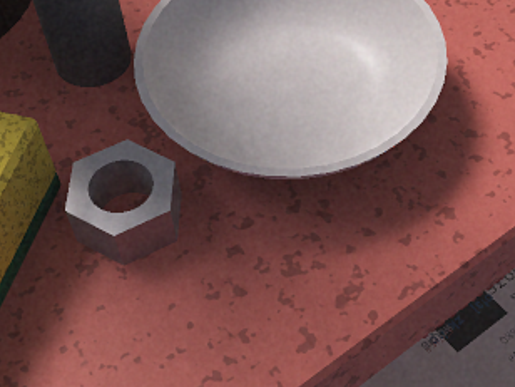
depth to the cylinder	29.6 cm
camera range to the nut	29.5 cm
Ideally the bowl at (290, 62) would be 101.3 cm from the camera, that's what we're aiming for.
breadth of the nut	3.6 cm
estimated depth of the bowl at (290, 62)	32.4 cm
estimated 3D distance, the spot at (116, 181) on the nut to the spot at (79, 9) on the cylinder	5.7 cm
